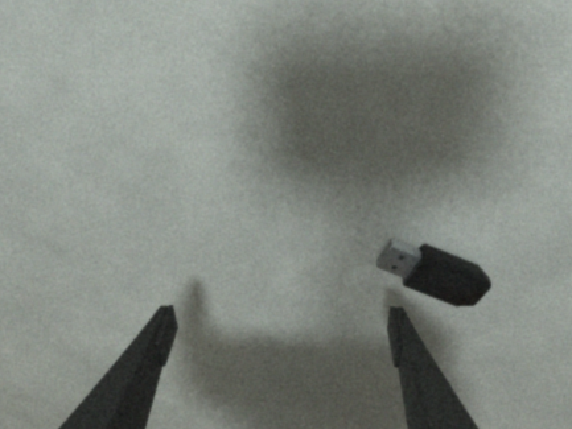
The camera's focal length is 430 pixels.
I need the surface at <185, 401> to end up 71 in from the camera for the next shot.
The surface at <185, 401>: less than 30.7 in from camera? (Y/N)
Y

